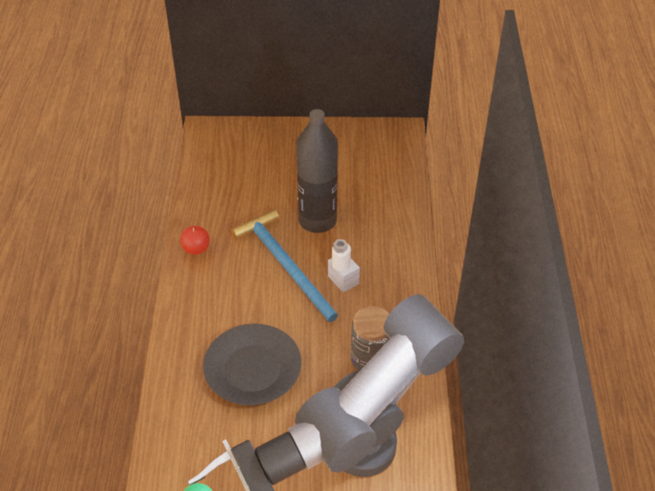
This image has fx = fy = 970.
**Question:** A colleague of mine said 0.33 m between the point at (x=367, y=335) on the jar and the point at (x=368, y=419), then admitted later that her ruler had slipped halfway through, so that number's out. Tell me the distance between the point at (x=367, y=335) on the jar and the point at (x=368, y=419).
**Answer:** 0.26 m

